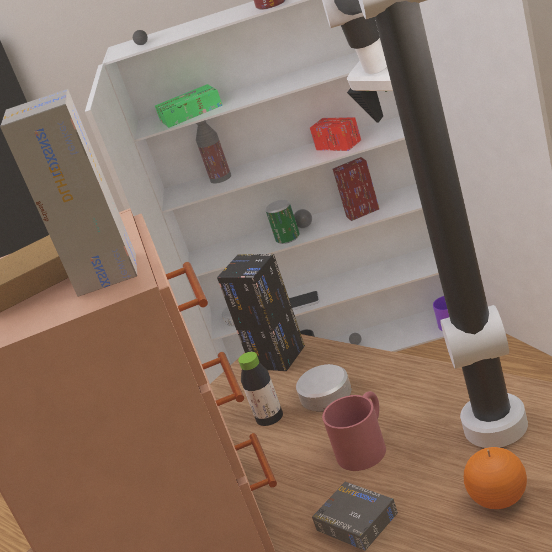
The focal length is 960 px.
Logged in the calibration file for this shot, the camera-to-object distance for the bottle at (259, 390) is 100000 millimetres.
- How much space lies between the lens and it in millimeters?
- About 1493 millimetres, going by the photo. Is 100000 millimetres a typo?
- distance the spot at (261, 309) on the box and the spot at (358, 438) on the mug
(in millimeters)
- Approximately 331 millimetres
